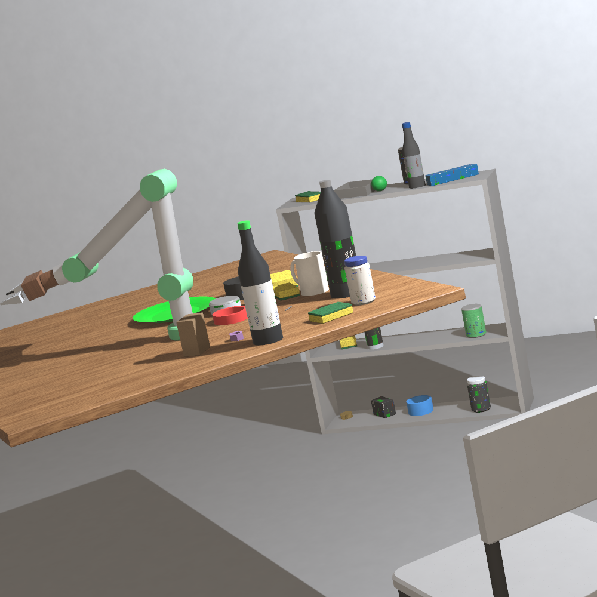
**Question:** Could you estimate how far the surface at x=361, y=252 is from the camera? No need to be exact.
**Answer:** 6.2 metres.

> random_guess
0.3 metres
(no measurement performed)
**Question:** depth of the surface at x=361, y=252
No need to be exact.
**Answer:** 6.2 metres.

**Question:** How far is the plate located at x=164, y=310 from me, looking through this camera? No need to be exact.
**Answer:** 4 metres.

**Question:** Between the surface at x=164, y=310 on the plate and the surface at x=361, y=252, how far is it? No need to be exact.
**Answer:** 2.3 metres.

